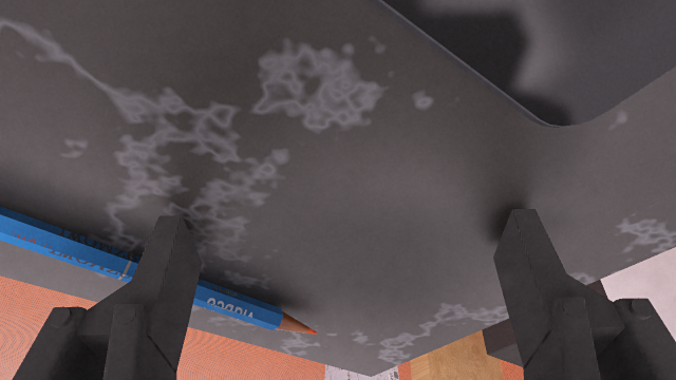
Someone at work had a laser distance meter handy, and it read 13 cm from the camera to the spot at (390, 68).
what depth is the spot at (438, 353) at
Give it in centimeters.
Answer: 269.6
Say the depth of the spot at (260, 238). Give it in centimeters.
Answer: 19.2
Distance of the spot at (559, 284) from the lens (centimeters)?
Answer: 15.2
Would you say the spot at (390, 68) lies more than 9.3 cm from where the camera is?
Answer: yes
